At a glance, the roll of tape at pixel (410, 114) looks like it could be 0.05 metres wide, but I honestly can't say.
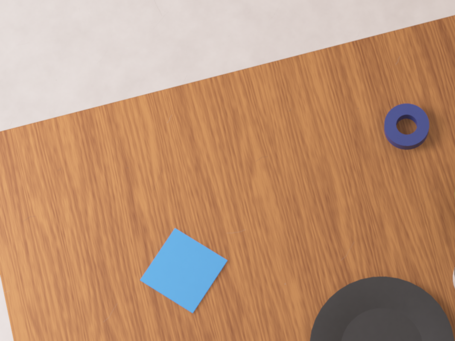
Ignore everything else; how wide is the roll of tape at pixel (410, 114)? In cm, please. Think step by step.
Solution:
Depth ≈ 233.6 cm
Endpoints: (384, 126), (429, 126)
Apparent size = 429 - 384 = 45 px
Focal length ≈ 1550 px
True size = depth * apparent size / focal length = 233.6 * 45 / 1550 = 6.8 cm
